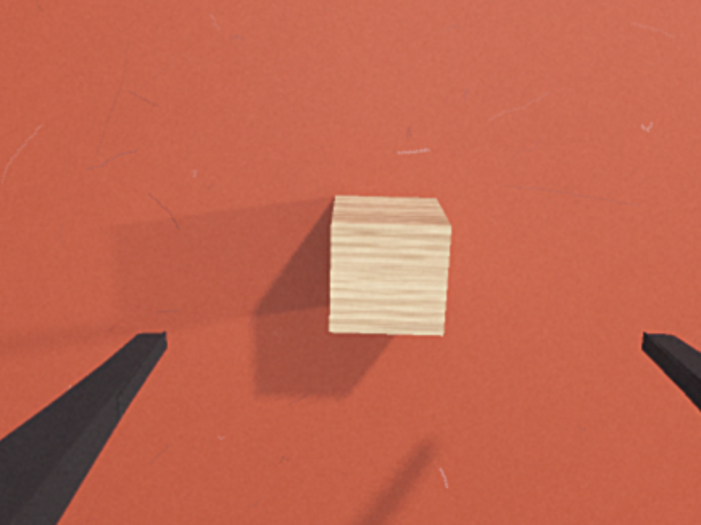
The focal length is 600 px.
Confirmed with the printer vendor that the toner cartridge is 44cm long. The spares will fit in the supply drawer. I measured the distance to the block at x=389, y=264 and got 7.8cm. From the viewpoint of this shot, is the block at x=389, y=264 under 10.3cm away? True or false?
True.
